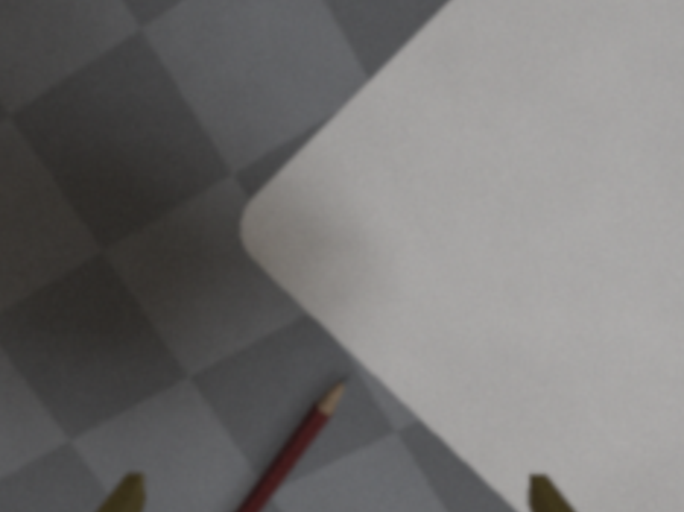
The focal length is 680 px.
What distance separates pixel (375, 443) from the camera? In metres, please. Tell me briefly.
0.219 metres or so.
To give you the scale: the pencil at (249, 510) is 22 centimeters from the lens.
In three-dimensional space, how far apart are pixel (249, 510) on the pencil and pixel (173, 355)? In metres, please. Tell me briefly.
0.054 metres
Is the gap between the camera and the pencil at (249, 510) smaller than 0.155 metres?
no
